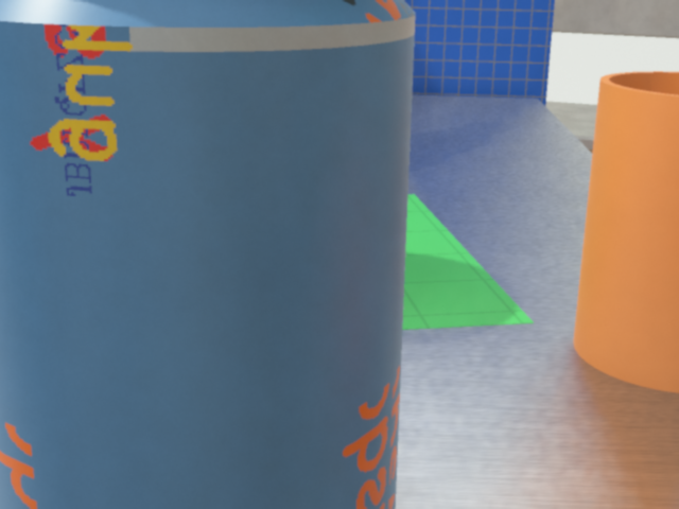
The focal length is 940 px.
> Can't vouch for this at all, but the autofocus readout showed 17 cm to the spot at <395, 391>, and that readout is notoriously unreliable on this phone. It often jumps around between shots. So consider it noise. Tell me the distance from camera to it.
17.3 cm
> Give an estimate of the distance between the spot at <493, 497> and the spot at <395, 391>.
9.7 cm
